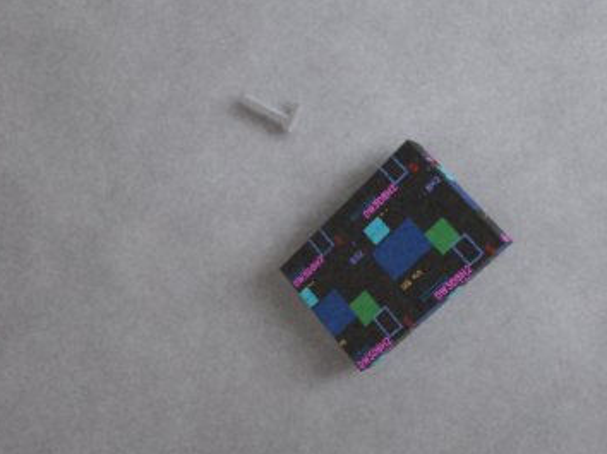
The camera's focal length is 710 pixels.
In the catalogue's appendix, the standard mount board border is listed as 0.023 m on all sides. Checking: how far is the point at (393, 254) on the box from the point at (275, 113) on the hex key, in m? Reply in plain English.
I'd say 0.109 m.
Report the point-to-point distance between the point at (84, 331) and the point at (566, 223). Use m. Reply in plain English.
About 0.31 m apart.
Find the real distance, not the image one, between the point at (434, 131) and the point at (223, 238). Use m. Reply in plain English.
About 0.141 m, straight-line.
